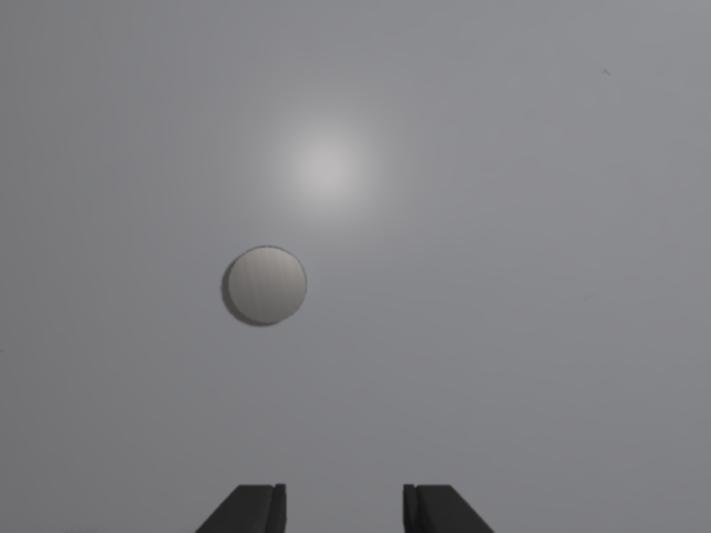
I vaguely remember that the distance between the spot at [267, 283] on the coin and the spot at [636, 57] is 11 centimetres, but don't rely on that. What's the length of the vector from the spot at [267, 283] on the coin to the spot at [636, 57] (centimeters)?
10 centimetres
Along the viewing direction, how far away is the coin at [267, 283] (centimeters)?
14 centimetres, roughly.
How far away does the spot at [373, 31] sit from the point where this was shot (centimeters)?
That's 13 centimetres.
